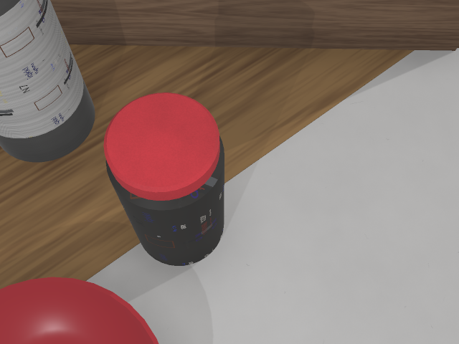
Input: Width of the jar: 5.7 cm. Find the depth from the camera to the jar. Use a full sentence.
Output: The camera is separated from the jar by 22.6 cm.
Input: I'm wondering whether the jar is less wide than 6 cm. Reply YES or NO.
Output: YES
